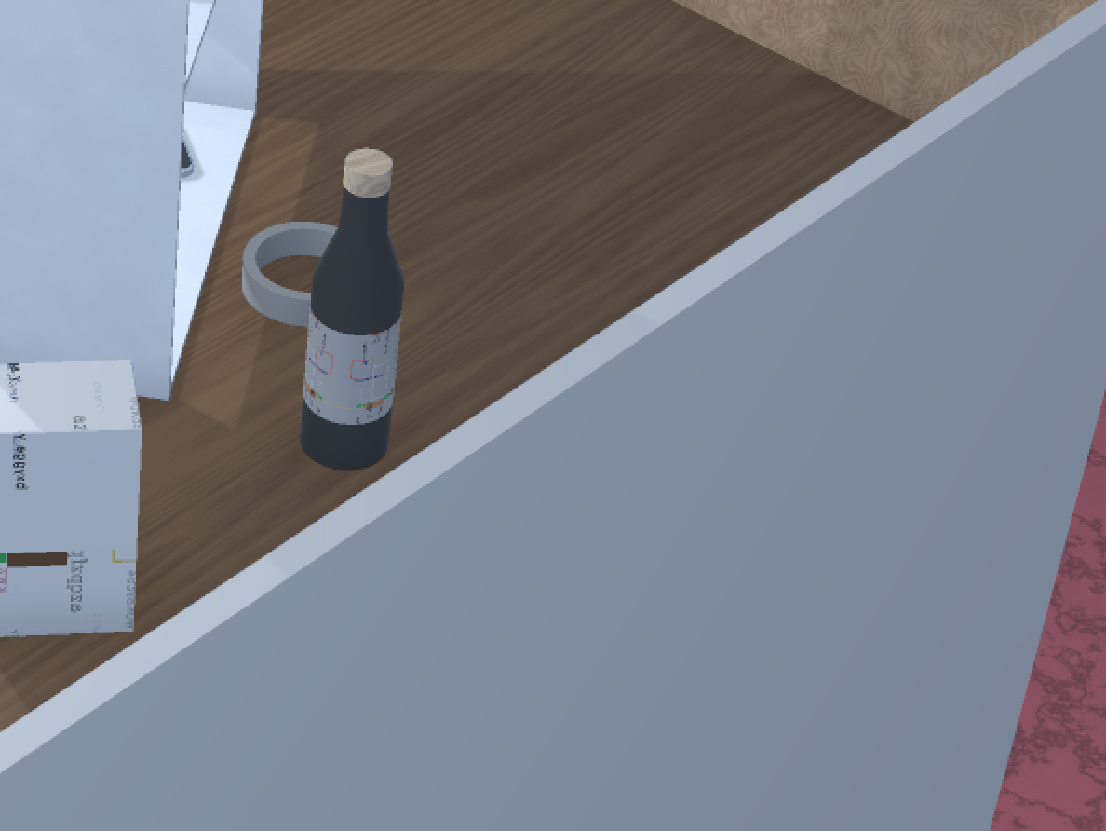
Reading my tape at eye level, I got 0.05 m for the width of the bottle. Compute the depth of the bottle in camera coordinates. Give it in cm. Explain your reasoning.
Actual span = 5.0 cm, as given
Endpoints: (312, 306), (401, 313)
Span in pixels = sqrt((401 - 312)^2 + (313 - 306)^2) = 89 px
Focal length: about 3090 px
Distance = focal length * actual span / span in pixels = 3090 * 5.0 / 89 = 173.6 cm
